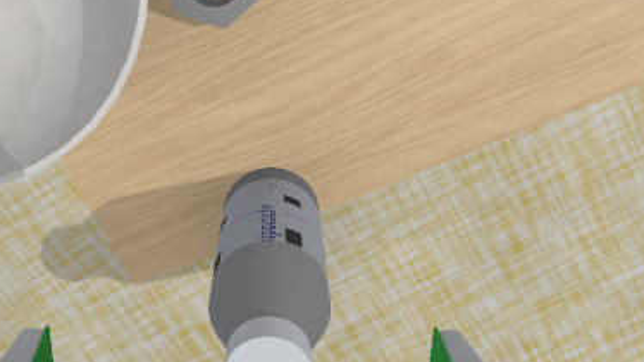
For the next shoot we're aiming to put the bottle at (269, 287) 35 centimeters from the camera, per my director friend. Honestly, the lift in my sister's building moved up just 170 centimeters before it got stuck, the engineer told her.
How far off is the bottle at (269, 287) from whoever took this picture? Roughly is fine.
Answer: 28 centimeters
